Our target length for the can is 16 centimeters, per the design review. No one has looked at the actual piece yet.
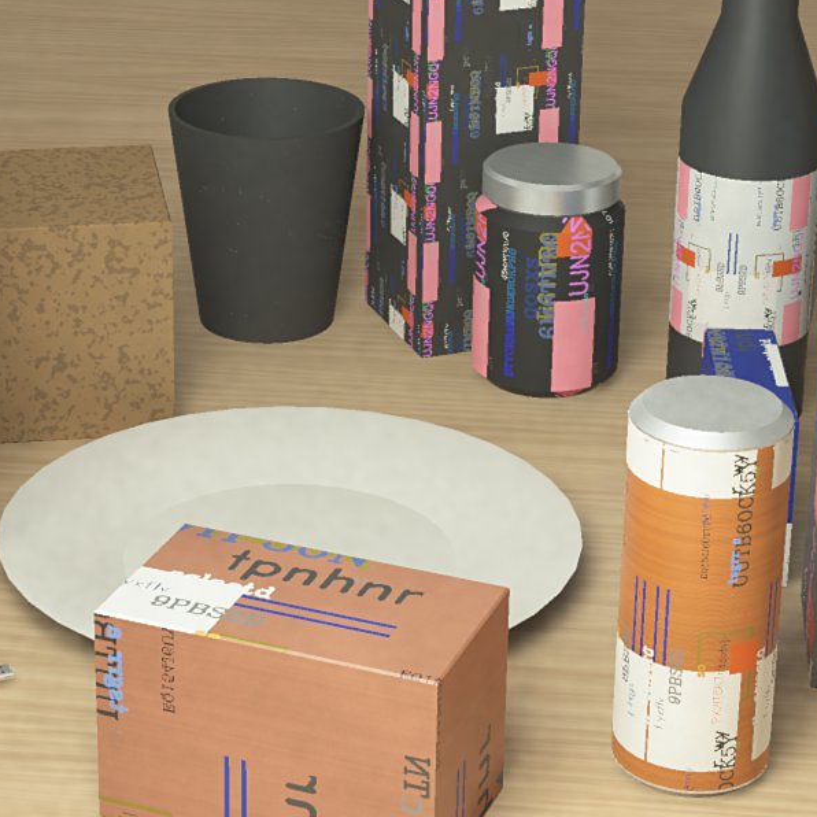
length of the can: 14 centimeters.
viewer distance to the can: 89.6 centimeters.
